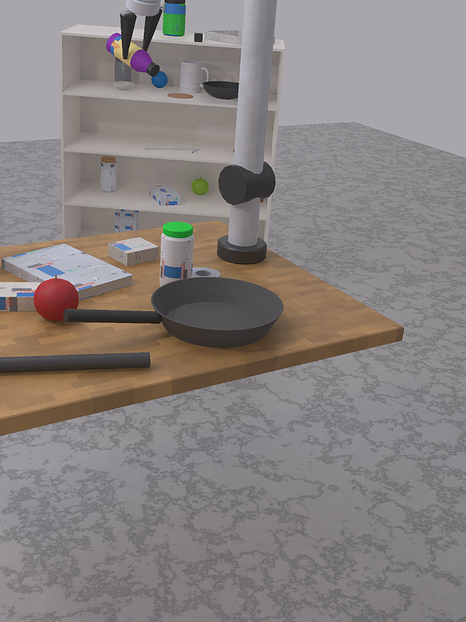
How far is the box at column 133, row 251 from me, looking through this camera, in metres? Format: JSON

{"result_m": 1.75}

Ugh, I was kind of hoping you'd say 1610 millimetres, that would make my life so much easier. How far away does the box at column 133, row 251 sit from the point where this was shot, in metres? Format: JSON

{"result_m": 1.75}

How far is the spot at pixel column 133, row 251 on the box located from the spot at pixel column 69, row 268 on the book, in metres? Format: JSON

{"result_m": 0.15}

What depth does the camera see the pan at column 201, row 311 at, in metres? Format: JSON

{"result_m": 1.56}

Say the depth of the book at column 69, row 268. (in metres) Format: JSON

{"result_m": 1.66}

